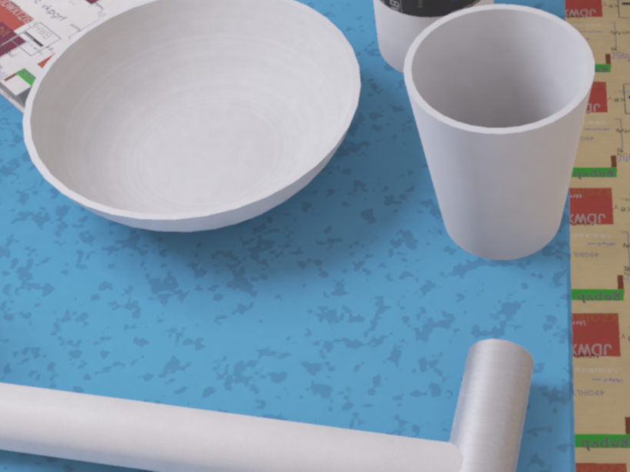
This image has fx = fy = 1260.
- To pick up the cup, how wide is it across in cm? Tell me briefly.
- My estimate is 6.9 centimetres.
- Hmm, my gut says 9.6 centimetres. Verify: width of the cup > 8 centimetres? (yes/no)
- no
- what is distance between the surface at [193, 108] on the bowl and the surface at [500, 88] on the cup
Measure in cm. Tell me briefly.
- It comes to 16.2 centimetres.
